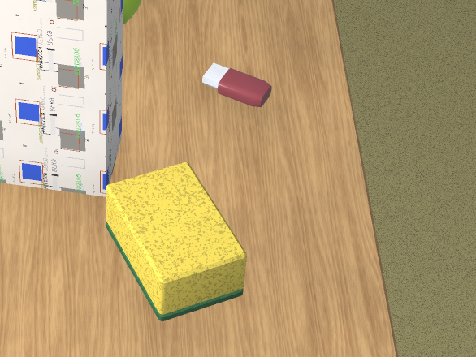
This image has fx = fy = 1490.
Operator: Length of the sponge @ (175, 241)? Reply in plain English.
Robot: It's 10 centimeters long.
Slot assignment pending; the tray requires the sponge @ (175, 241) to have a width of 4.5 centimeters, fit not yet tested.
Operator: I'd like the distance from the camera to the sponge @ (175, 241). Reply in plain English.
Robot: Roughly 95.6 centimeters from the viewpoint.
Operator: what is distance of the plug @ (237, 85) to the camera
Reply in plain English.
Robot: About 110 centimeters from the camera.
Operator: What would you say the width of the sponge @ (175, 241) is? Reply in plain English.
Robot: Just about 7 centimeters.
